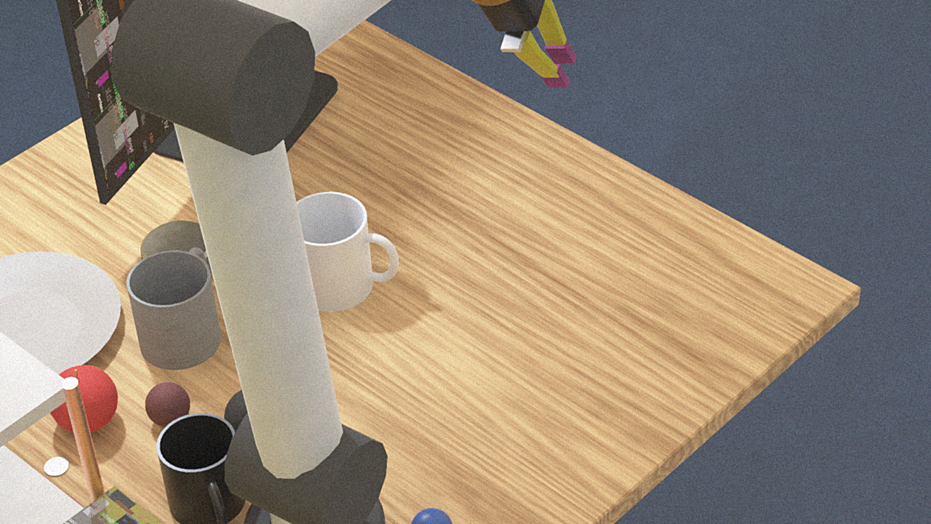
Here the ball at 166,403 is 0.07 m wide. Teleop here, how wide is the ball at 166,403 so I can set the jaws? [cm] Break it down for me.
Actual size = 7.0 cm (from the question)
There's nothing to calculate: the width is 7.0 cm.
